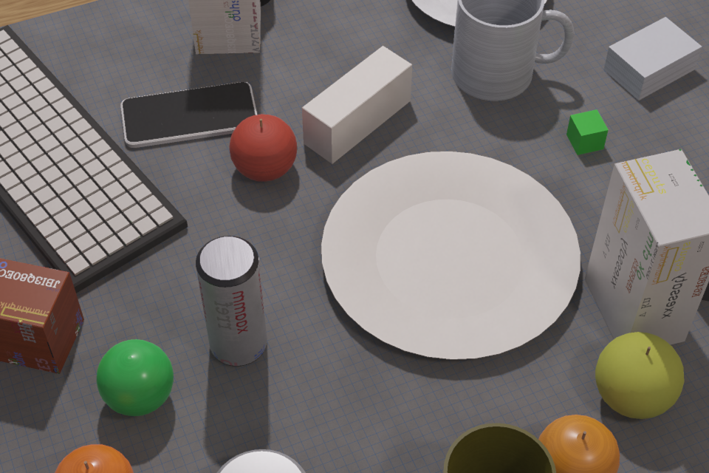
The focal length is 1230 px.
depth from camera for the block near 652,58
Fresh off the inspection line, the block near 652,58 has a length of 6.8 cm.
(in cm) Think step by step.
Real size = 6.8 cm (from the question)
Opposite edges: (614, 78), (690, 37)
Apparent size = sqrt((690 - 614)^2 + (78 - 37)^2) = 86 px
Depth = focal length * real size / apparent size = 1230 * 6.8 / 86 = 97.3 cm
